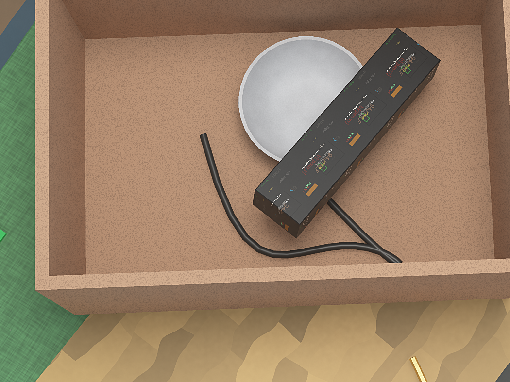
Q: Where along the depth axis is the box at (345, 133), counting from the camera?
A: Around 1.23 m.
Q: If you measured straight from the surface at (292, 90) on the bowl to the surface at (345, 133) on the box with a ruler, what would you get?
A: Roughly 0.11 m.
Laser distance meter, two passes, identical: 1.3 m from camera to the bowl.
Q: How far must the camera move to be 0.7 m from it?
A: That would be 0.6 m.
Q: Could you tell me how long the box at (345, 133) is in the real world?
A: It's 0.2 m long.
